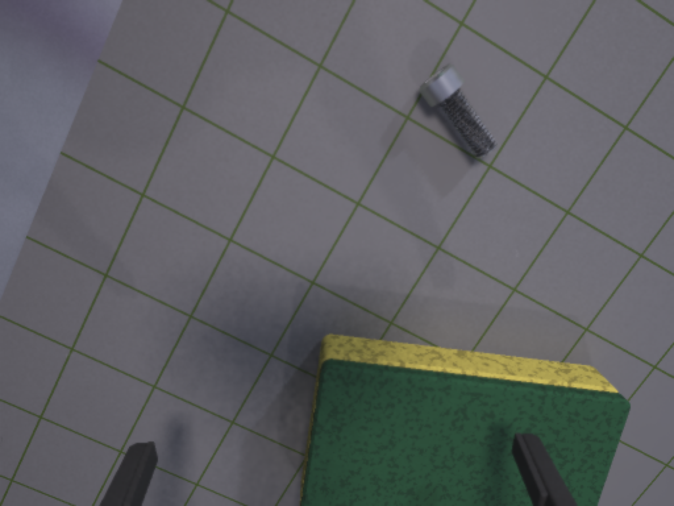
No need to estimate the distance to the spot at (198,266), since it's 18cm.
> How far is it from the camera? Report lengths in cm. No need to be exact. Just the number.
18
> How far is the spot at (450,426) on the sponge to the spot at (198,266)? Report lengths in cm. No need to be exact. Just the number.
10
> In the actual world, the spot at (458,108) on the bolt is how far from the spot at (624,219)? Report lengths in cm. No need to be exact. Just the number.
7
